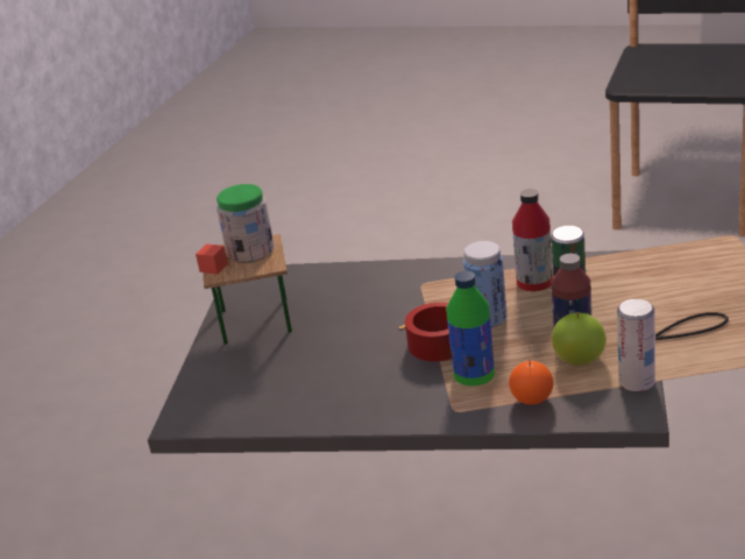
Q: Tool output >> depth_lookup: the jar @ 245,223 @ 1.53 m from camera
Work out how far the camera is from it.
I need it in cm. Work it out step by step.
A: Depth ≈ 153.0 cm, as given
Answer: 153.0 cm
